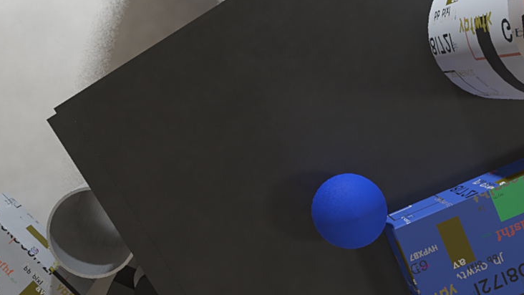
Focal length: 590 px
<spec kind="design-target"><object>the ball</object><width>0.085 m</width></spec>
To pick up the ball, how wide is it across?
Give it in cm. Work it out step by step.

Distance from the camera ~ 32.8 cm
Edge pixels: (311, 211), (386, 211)
Size in the image = 386 - 311 = 75 px
Actual size = distance from the camera * size in the image / focal length = 32.8 * 75 / 590 = 4.2 cm
